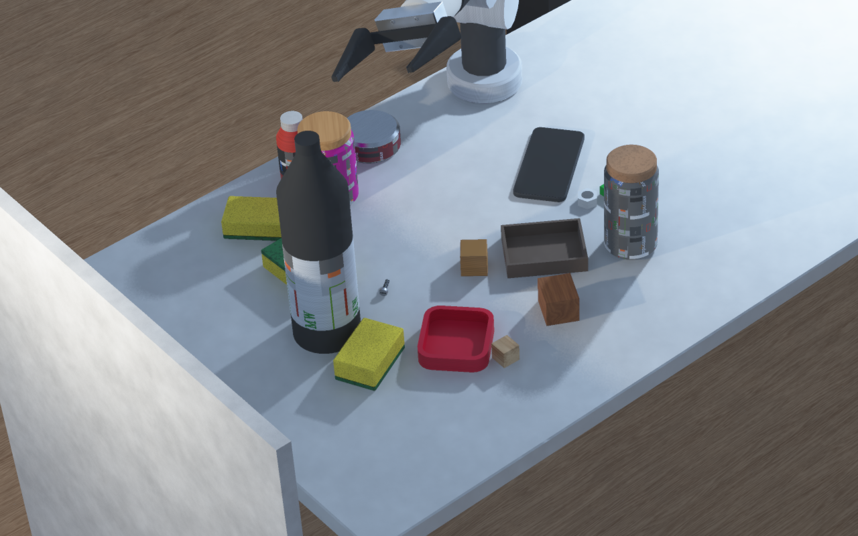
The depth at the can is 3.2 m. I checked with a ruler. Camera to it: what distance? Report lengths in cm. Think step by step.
Distance from the camera ≈ 320.0 cm (as stated)
So the depth is 320.0 cm.
